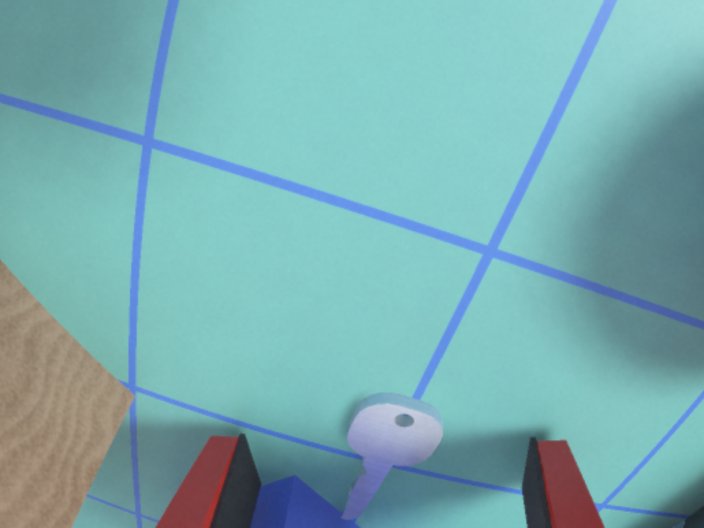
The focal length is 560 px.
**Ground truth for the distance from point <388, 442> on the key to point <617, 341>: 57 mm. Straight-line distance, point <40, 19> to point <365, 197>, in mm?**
I get 70 mm.

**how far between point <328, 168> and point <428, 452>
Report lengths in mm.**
72 mm

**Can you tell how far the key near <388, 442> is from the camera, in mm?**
The depth is 127 mm.

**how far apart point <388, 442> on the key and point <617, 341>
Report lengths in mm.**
Based on your figure, 57 mm.

